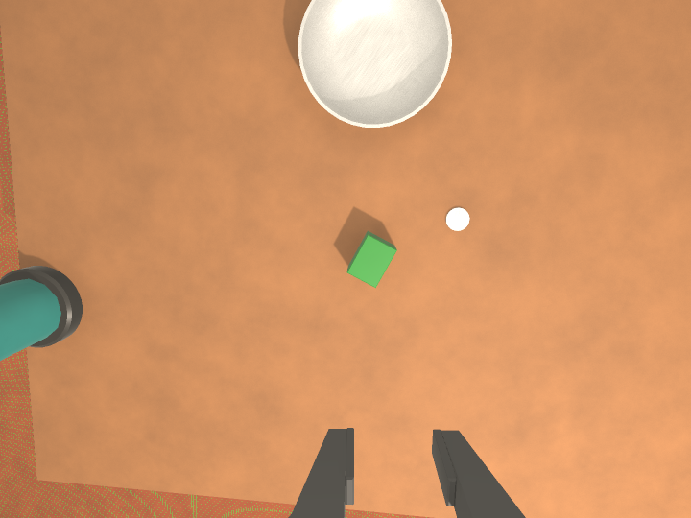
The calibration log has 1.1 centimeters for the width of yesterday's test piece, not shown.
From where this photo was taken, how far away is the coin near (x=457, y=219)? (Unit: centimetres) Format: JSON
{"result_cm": 41.9}
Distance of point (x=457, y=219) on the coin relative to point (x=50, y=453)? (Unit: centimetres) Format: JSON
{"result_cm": 55.6}
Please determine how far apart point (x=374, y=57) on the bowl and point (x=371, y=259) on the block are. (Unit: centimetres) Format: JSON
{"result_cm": 19.6}
